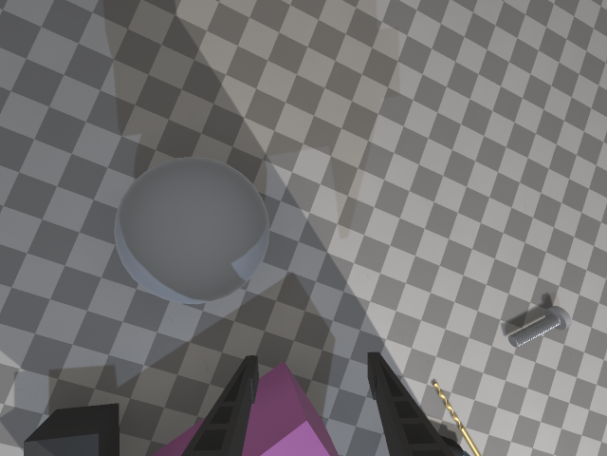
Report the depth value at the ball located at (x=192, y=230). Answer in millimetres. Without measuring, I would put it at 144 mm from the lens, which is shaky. 134
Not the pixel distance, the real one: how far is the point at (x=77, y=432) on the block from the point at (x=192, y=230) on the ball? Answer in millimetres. 112
